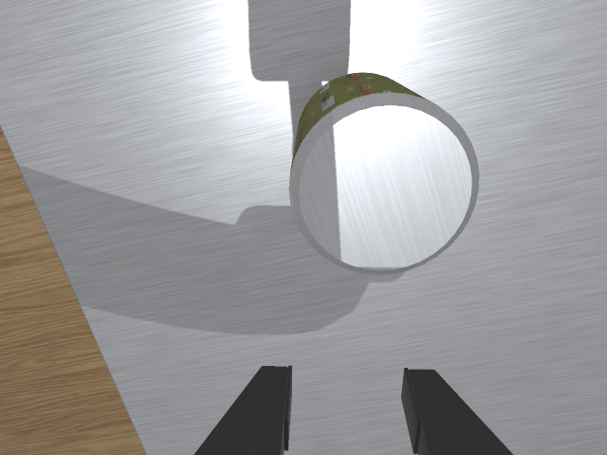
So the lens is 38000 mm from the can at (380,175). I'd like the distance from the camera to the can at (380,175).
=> It looks closer to 186 mm, so I'd double-check that 38000 mm.
